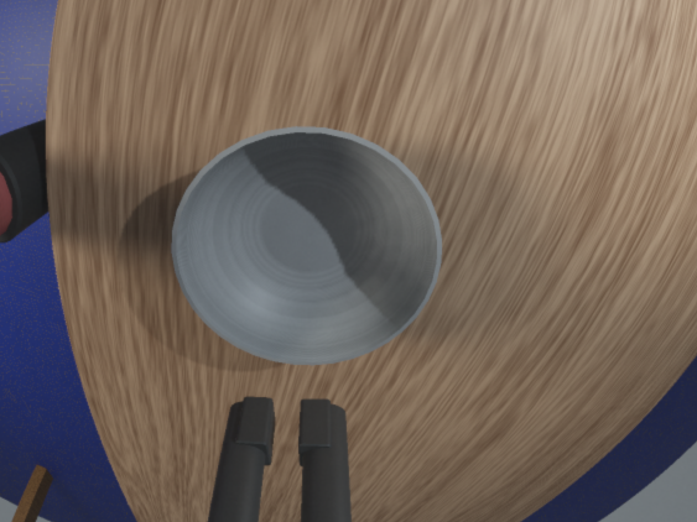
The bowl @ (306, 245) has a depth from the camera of 26 cm.
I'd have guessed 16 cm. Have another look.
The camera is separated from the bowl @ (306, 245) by 26 cm.
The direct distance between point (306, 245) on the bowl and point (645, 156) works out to 30 cm.
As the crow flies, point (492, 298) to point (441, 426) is 18 cm.
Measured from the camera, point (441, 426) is 39 cm away.
